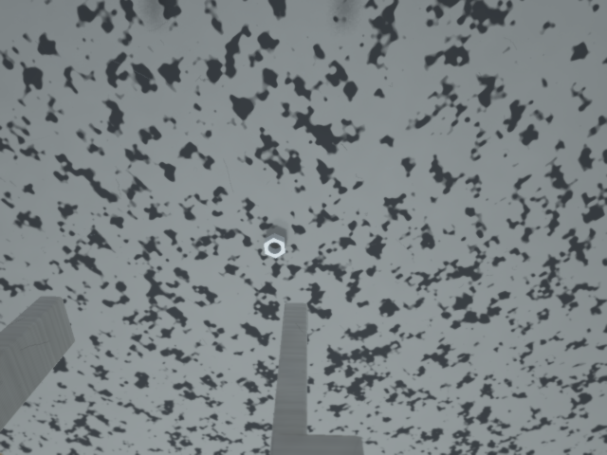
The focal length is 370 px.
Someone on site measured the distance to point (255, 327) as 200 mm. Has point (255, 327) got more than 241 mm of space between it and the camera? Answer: No.
